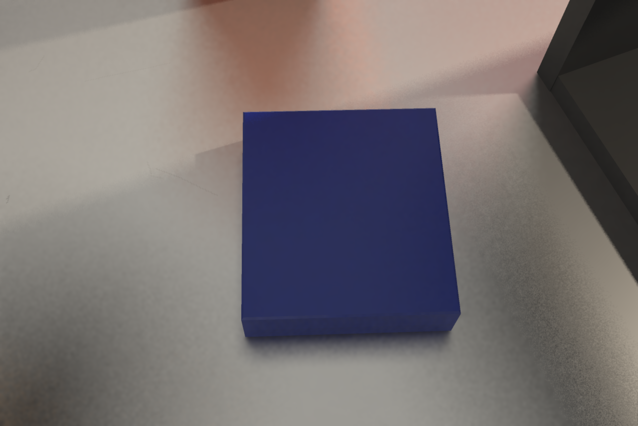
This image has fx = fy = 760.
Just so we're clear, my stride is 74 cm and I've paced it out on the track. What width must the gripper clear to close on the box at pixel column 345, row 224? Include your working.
Distance from the camera ≈ 28.7 cm
Endpoints: (242, 224), (448, 218)
Size in pixels = √((448 − 242)² + (224 − 218)²) = 206 px
Actual size = distance from the camera × size in pixels / focal length = 28.7 × 206 / 760 = 7.8 cm
